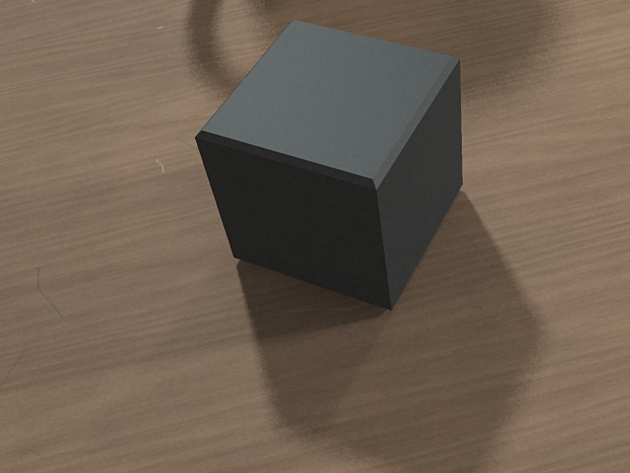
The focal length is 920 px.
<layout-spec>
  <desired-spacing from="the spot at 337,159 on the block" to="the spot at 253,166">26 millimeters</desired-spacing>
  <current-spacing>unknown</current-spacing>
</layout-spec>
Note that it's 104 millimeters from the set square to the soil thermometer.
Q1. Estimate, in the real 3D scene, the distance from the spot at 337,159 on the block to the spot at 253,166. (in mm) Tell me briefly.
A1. roughly 22 millimeters

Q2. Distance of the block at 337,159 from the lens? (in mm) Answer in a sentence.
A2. It's 207 millimeters away.

